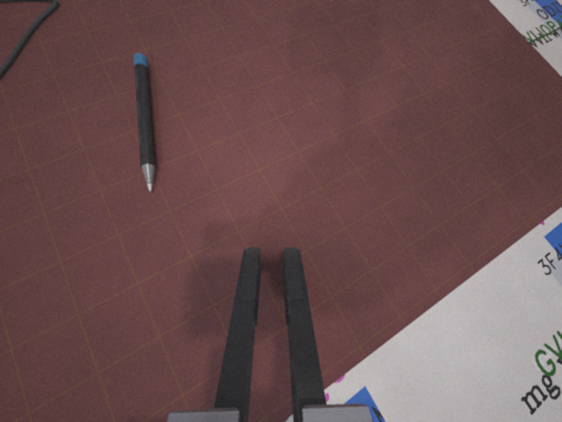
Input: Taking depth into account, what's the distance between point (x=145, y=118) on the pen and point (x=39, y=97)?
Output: approximately 0.083 m
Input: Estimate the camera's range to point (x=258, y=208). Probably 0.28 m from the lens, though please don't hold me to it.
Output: approximately 0.142 m
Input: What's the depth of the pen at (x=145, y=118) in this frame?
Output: approximately 0.14 m
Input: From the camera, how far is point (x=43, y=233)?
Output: approximately 0.124 m
